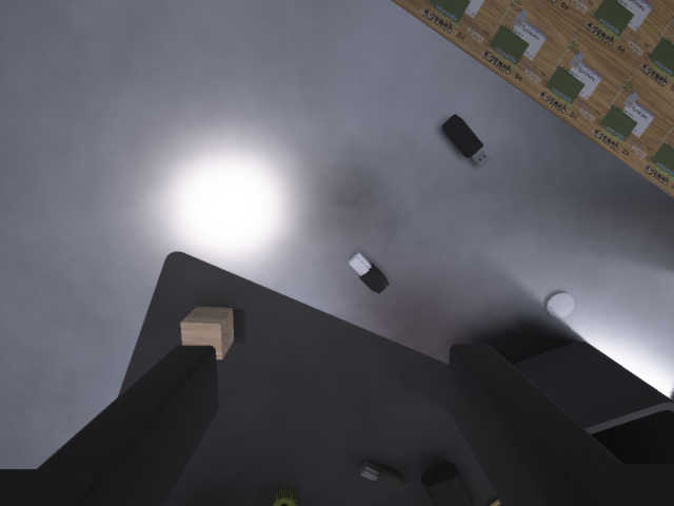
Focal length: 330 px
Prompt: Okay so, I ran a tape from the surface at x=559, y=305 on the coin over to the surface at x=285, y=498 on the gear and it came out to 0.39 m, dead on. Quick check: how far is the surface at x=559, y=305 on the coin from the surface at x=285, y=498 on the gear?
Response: 0.39 m

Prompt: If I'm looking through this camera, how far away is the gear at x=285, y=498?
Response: 0.399 m

